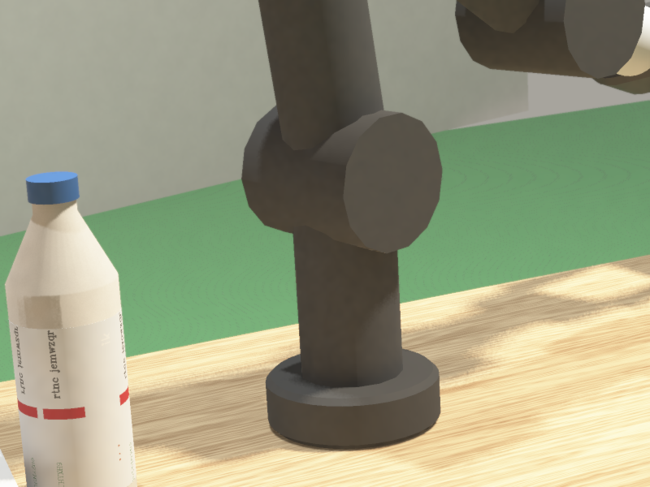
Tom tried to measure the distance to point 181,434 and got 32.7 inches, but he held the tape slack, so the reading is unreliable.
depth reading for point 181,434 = 43.2 inches
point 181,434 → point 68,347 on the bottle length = 7.2 inches
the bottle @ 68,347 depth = 36.9 inches
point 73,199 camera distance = 37 inches
